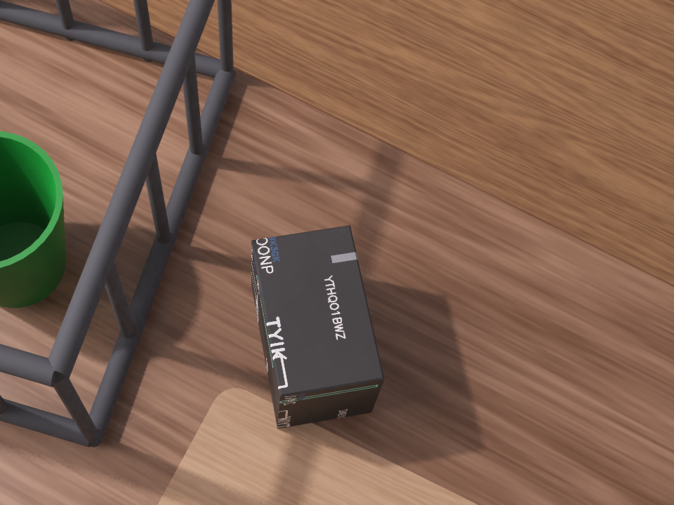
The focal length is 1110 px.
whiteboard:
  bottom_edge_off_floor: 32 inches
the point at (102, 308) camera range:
22.2 inches
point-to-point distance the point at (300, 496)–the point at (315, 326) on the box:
3.5 inches
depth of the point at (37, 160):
20.3 inches
